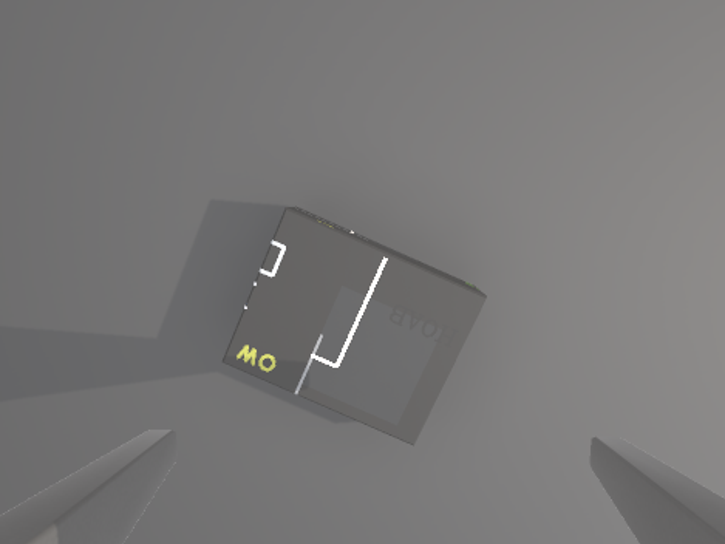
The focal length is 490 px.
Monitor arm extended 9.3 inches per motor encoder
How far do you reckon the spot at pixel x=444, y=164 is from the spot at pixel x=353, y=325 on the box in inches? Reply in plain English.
Measured point to point, the spot at pixel x=353, y=325 on the box and the spot at pixel x=444, y=164 are 2.9 inches apart.
